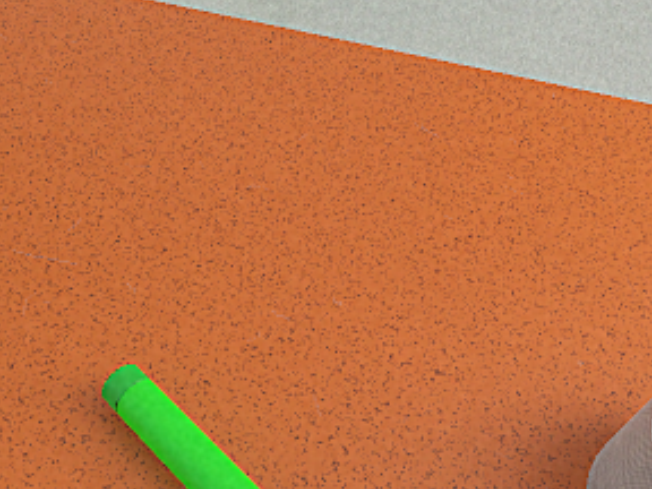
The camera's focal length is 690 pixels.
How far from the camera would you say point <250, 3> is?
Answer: roughly 2308 mm
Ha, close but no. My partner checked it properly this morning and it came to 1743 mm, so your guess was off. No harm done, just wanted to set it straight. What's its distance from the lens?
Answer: 1743 mm
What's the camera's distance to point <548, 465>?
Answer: roughly 214 mm
